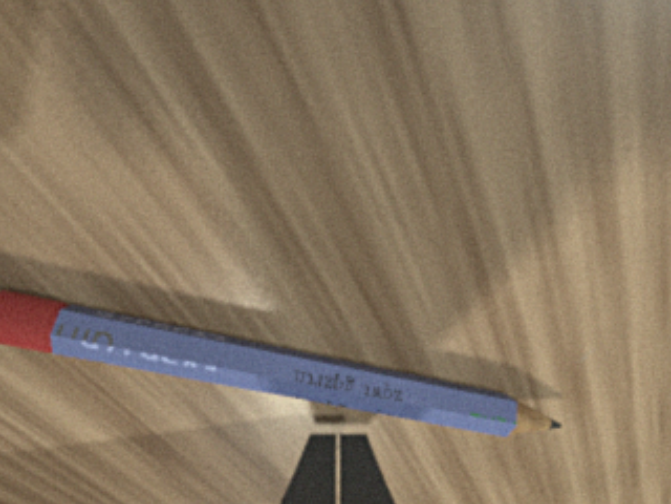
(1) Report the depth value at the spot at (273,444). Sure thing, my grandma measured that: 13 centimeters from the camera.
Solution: 13 centimeters
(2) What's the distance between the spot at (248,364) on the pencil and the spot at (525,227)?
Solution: 6.4 centimeters
